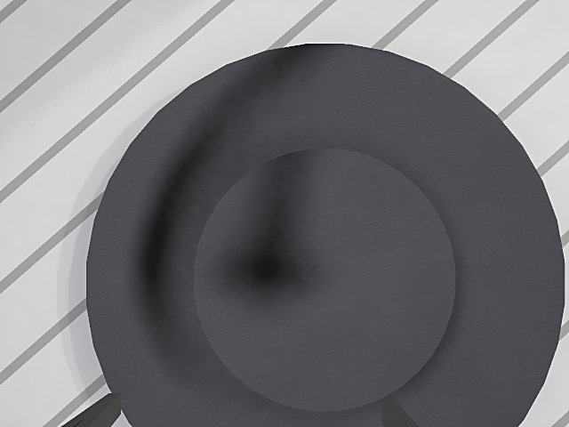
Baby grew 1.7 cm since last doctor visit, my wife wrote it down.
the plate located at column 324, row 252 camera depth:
23.1 cm
